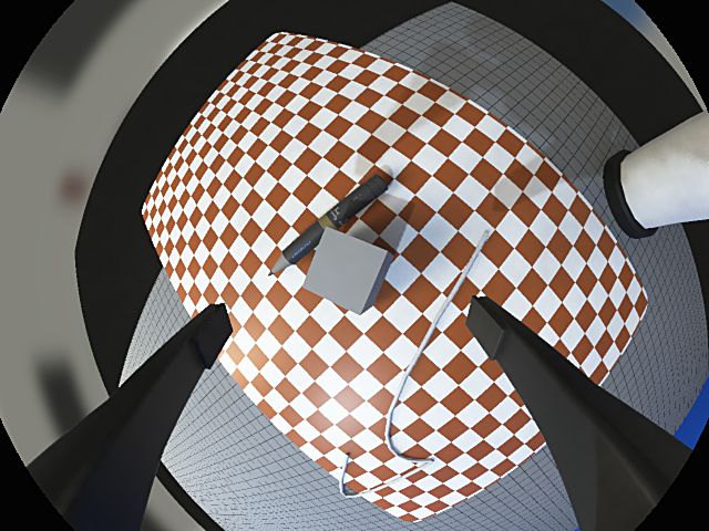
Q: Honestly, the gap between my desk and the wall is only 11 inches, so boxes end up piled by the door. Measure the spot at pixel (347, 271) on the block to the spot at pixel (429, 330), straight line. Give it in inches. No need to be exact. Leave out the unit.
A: 3
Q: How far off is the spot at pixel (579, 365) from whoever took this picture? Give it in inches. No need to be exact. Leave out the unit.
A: 5
